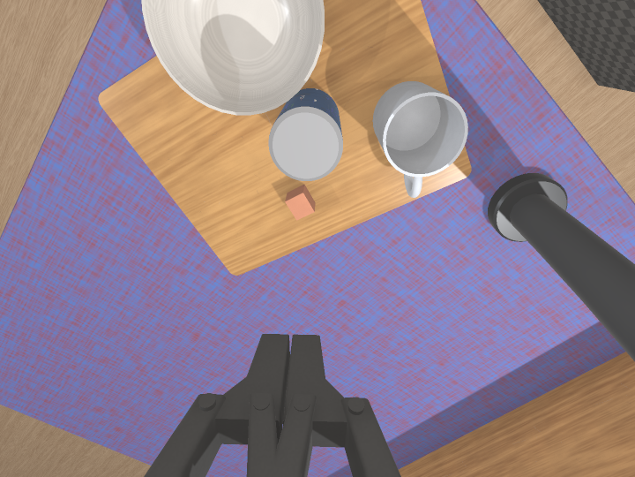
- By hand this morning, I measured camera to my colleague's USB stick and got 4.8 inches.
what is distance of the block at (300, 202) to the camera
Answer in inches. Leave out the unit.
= 17.1
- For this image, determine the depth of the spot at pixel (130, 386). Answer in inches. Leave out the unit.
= 26.4
